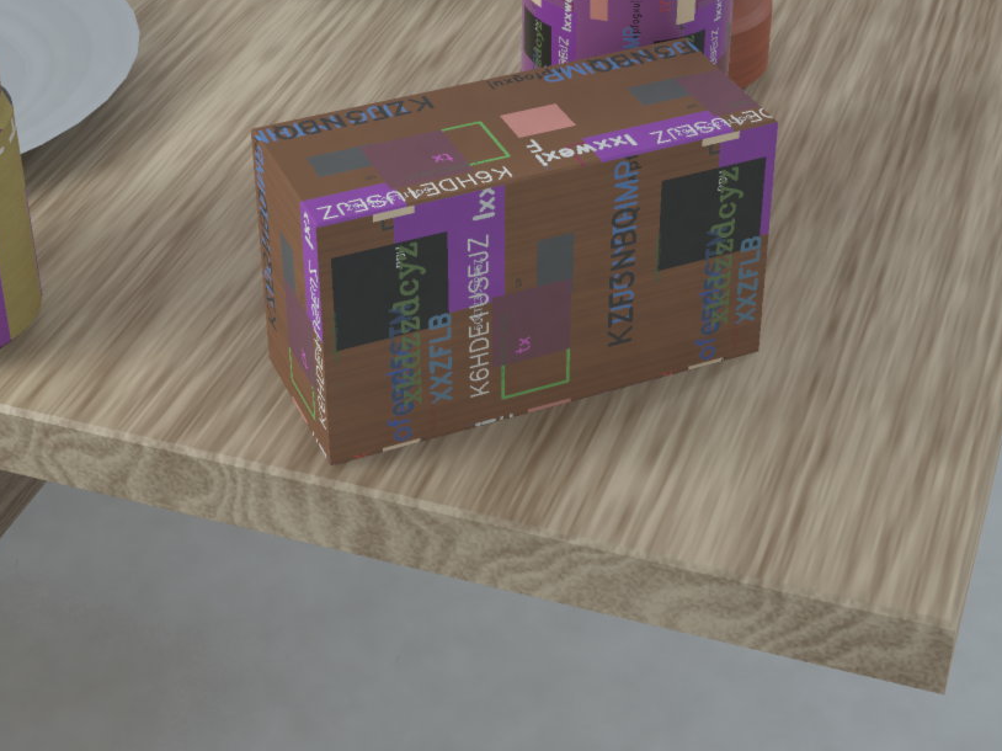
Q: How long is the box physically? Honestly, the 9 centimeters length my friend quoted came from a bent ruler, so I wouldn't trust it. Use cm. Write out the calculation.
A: Depth ≈ 67.6 cm
Edges: (265, 302), (771, 195)
Apparent size = √((771 - 265)² + (302 - 195)²) = 517 px
Focal length ≈ 2040 px
Actual size = depth × apparent size / focal length = 67.6 × 517 / 2040 = 17.1 cm
